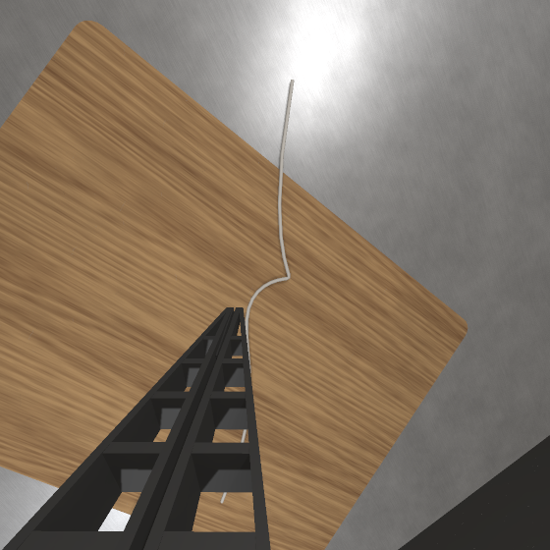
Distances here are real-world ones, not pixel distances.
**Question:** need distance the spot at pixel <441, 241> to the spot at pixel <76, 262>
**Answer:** Approximately 42 cm.

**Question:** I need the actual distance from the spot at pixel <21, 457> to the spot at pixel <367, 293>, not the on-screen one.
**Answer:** Approximately 41.2 cm.

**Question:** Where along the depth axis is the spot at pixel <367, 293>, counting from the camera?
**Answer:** Approximately 27 cm.

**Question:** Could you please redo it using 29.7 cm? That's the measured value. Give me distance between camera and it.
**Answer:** 29.7 cm.

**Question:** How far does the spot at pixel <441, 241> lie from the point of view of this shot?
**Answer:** Approximately 31 cm.

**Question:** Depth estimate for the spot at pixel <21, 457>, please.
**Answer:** Approximately 24.2 cm.

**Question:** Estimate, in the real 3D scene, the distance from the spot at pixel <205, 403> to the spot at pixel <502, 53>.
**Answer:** Approximately 53.6 cm.

